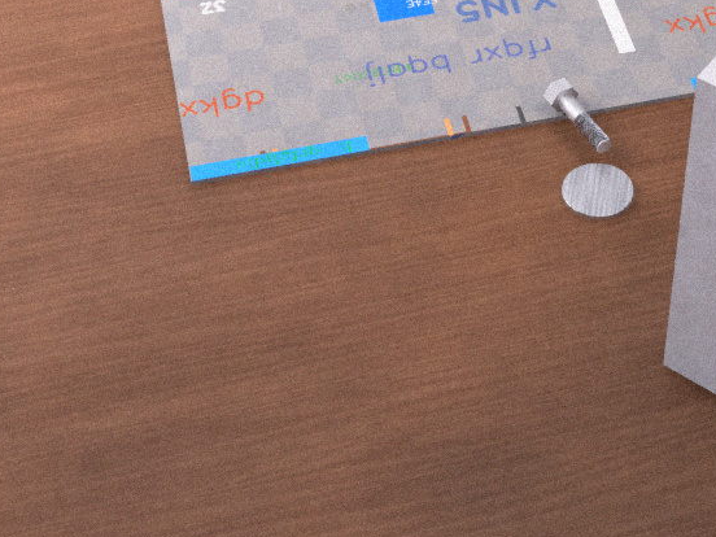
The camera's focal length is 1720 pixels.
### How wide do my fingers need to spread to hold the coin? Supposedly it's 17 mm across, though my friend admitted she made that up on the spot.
23 mm

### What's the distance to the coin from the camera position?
562 mm

